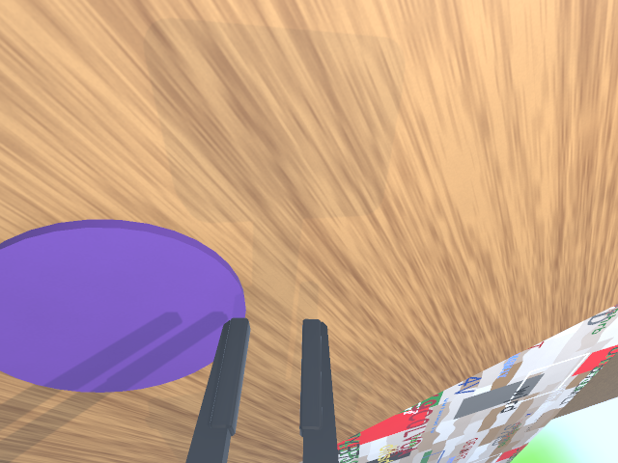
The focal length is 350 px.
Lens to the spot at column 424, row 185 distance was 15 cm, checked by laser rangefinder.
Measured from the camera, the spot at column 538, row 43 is 12.2 cm away.
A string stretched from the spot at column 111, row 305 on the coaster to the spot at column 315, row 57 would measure 12.2 cm.
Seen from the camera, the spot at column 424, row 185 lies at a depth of 15 cm.
